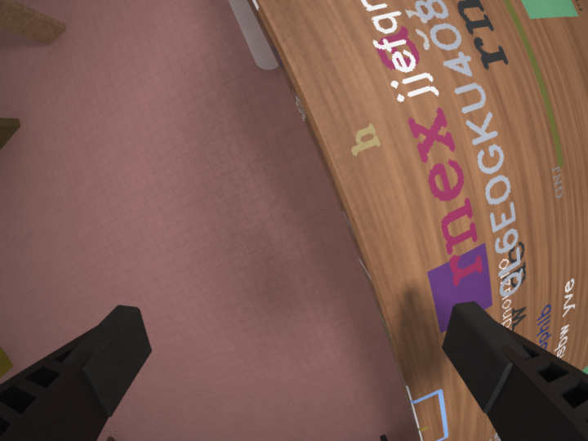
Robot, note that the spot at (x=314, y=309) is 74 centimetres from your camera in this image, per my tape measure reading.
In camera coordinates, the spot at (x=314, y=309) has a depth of 74 centimetres.
